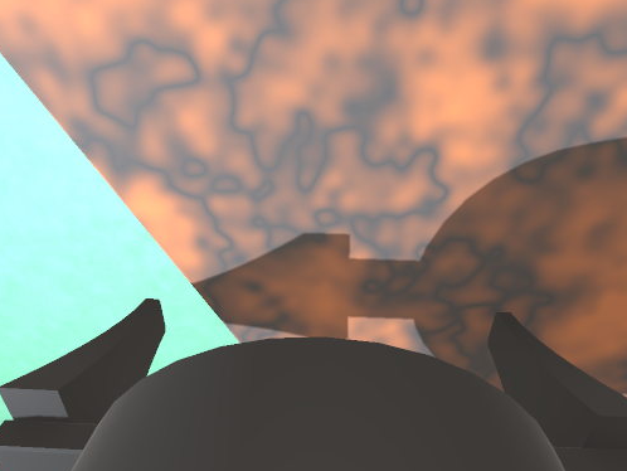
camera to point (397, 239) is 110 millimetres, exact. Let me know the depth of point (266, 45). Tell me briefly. The camera is 87 millimetres from point (266, 45).
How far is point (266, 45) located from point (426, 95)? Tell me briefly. I get 37 millimetres.
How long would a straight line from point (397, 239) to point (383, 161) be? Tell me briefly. 23 millimetres
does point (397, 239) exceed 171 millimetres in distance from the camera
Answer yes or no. No.
